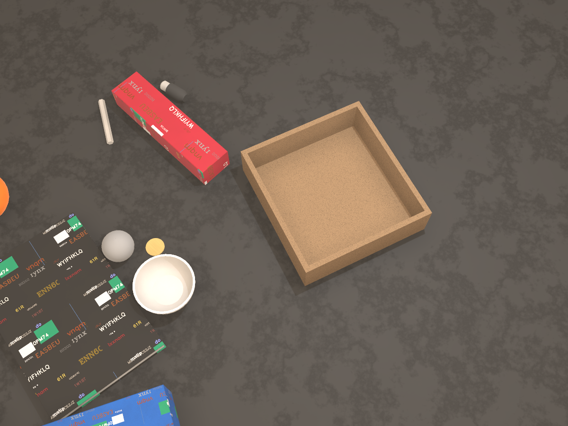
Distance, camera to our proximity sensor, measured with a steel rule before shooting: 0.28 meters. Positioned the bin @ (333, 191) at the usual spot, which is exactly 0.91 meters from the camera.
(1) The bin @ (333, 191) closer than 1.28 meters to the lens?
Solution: Yes
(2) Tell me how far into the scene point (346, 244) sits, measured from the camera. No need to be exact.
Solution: The depth is 0.88 meters.
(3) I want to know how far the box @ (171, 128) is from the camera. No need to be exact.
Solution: That's 0.92 meters.
